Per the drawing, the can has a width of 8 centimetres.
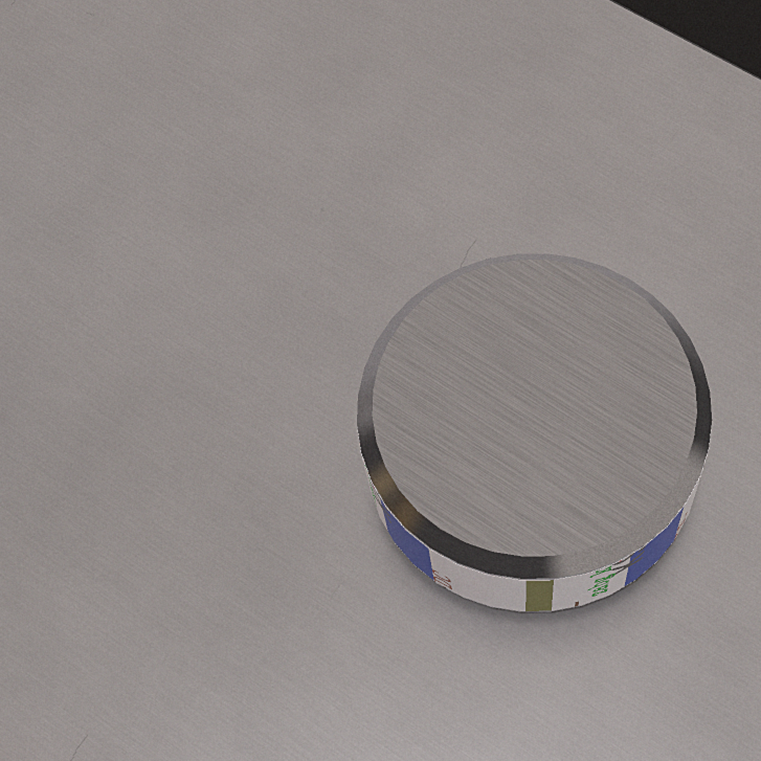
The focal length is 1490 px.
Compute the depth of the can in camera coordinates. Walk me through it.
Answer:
Real size ≈ 8.0 cm (your figure)
Opposite edges: (358, 432), (710, 432)
Size in the image = 710 − 358 = 352 px
Distance from the camera = focal length × real size / size in the image = 1490 × 8.0 / 352 = 33.9 cm
